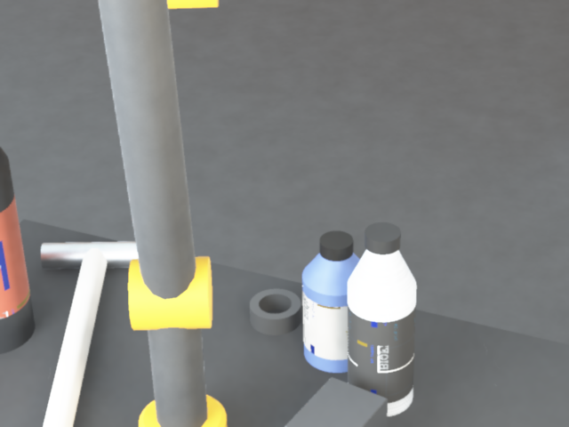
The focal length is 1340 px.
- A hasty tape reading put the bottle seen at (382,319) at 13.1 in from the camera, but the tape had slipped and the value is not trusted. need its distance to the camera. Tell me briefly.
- Somewhere near 44.3 in.
